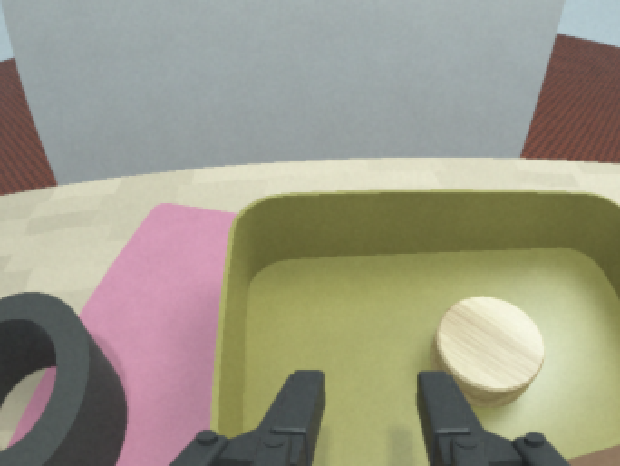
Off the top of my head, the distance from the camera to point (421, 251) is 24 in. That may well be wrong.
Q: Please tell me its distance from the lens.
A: 11.2 in
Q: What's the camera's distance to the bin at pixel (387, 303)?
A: 10.1 in
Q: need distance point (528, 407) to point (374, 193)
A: 5.8 in
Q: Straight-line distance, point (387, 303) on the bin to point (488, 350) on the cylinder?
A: 2.8 in
